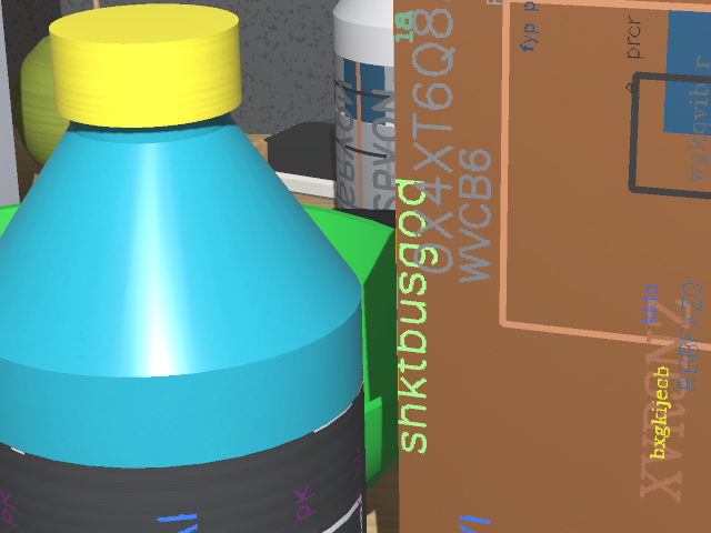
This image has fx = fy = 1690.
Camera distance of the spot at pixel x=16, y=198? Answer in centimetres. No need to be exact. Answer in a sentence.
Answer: The spot at pixel x=16, y=198 is at a depth of 62 cm.
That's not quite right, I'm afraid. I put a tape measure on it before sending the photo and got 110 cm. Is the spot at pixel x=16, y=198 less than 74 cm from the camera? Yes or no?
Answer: no
